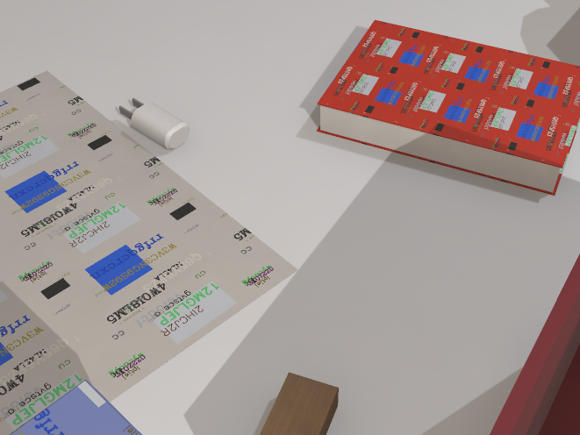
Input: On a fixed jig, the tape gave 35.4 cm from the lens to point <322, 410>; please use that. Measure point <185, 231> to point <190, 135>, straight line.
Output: Around 7.7 cm.
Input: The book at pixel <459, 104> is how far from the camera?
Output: Around 48.6 cm.
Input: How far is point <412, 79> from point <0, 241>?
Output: Around 24.5 cm.
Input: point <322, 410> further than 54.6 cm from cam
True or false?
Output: False.
